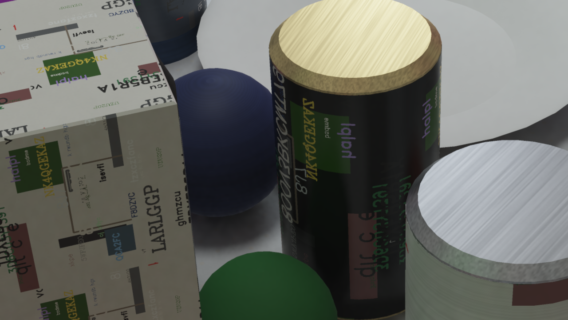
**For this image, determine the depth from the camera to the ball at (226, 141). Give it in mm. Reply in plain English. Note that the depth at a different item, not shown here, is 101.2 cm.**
I'd say 608 mm.

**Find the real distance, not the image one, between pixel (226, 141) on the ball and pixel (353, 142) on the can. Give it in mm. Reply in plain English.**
That's roughly 92 mm.

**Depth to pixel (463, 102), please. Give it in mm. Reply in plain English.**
Depth: 707 mm.

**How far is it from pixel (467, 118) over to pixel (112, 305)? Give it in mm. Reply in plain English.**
It's about 288 mm.

